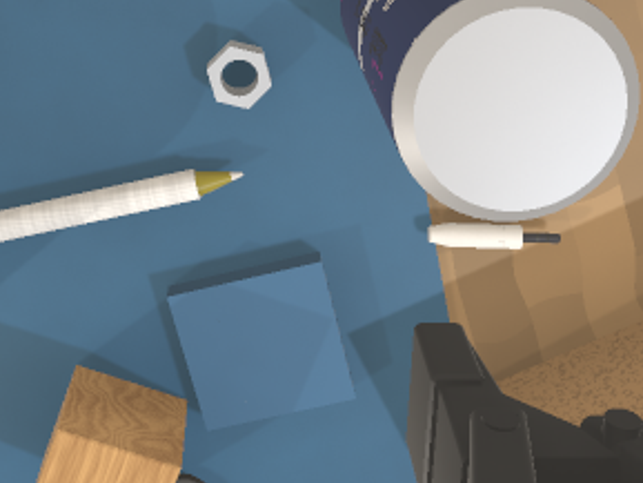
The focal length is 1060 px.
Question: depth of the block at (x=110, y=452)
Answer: Approximately 35.9 cm.

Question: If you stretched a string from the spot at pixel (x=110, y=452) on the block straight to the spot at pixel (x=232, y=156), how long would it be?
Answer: Approximately 10.8 cm.

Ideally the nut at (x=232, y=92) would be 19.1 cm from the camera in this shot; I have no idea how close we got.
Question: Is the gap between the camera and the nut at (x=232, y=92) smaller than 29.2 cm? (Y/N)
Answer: N.

